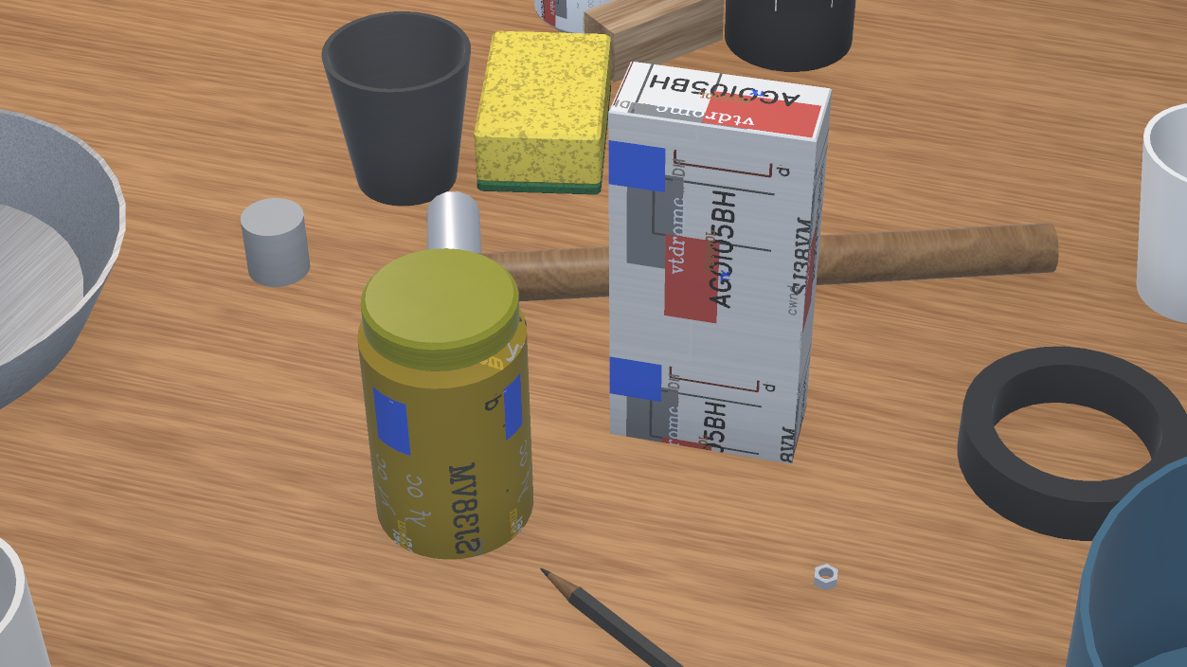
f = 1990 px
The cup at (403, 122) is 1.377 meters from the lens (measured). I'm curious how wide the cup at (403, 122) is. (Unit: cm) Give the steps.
Depth = 137.7 cm (from the question)
Endpoints: (341, 125), (466, 89)
Apparent size = sqrt((466 - 341)**2 + (125 - 89)**2) = 130 px
Actual size = depth * apparent size / focal length = 137.7 * 130 / 1990 = 9.0 cm
